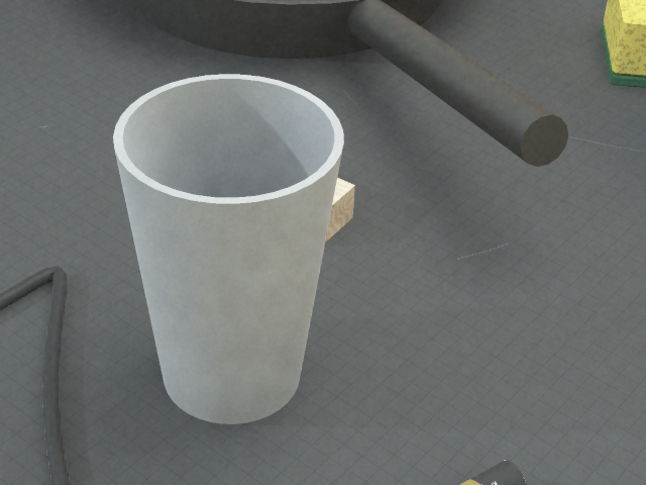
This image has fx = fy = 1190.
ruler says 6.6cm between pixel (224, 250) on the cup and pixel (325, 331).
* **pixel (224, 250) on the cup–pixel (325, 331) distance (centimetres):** 6.6
